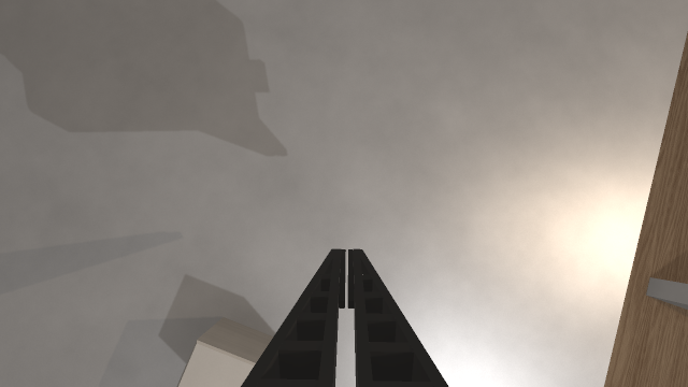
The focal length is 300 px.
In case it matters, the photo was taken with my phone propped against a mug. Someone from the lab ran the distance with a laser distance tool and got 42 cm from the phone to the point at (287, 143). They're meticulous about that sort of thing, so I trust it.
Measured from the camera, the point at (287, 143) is 42 cm away.
